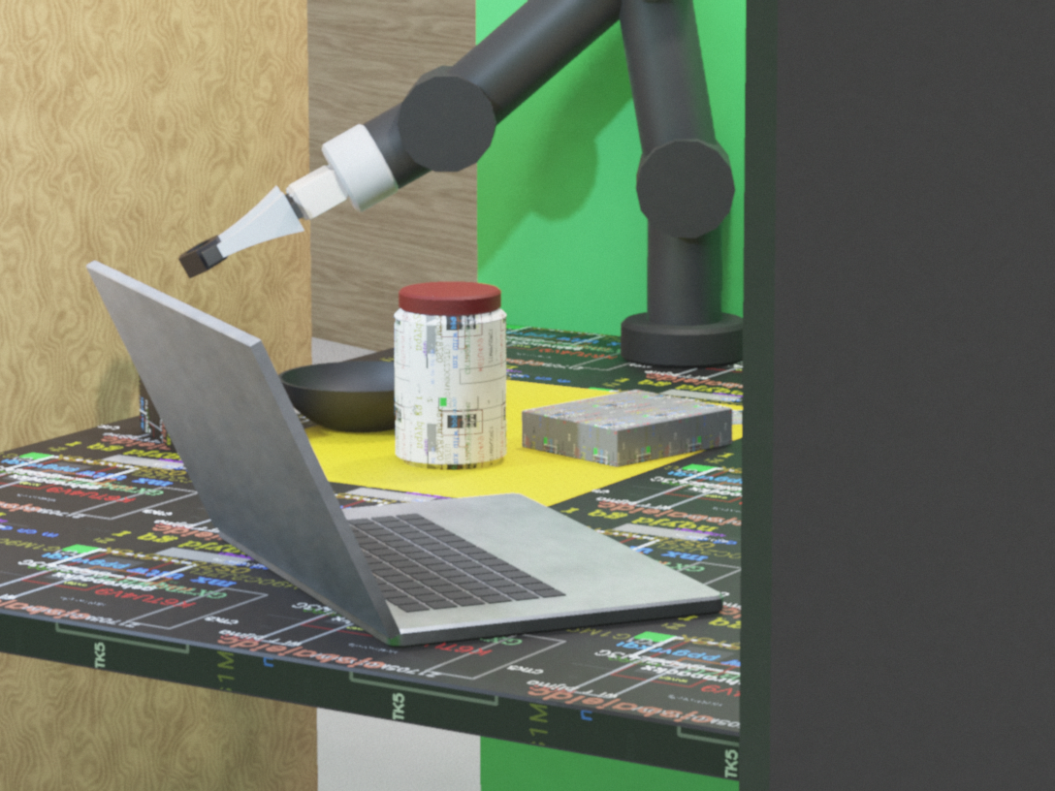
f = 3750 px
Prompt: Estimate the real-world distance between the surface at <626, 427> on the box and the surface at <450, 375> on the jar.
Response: about 0.14 meters

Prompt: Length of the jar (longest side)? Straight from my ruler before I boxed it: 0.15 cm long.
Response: 0.15 cm can't be right. It looks like about 0.15 meters.

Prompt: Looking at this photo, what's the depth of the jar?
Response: about 2.85 meters

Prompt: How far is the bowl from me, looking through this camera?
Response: about 2.97 meters

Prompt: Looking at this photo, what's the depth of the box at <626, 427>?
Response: about 2.88 meters

